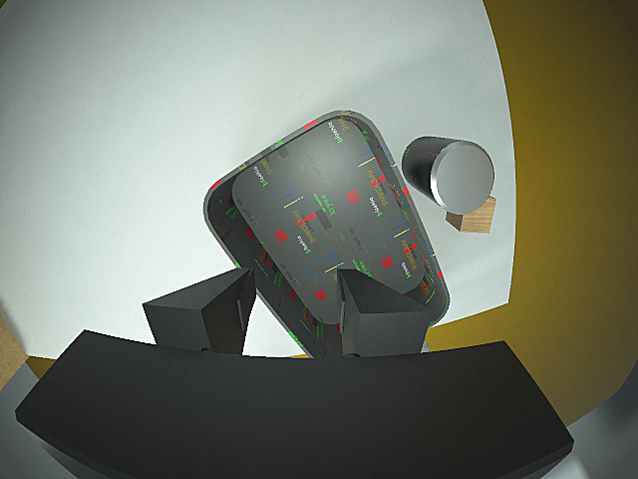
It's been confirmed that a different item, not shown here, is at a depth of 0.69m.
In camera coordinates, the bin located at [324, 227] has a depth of 0.37m.
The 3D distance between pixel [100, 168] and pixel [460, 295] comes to 0.628m.
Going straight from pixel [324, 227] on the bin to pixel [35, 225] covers 0.623m.
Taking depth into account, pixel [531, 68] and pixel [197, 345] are 1.588m apart.
